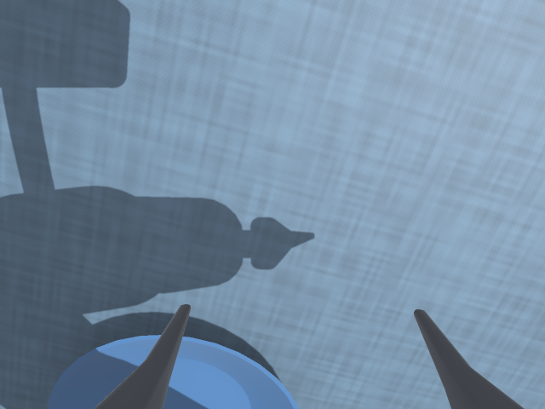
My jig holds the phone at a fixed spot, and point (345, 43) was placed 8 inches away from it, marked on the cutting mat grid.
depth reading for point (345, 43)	8 inches
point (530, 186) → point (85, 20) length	10 inches
